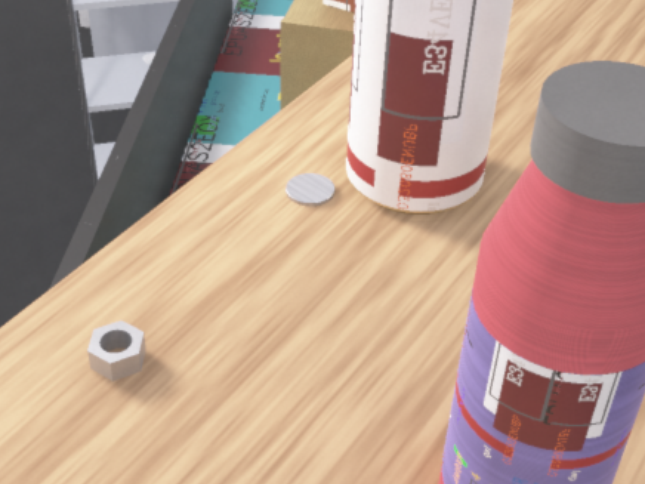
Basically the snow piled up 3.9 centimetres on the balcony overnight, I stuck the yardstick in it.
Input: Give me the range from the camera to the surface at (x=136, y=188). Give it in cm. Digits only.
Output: 108.5
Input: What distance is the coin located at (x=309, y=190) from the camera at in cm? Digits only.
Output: 38
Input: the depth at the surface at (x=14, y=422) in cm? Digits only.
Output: 29.2
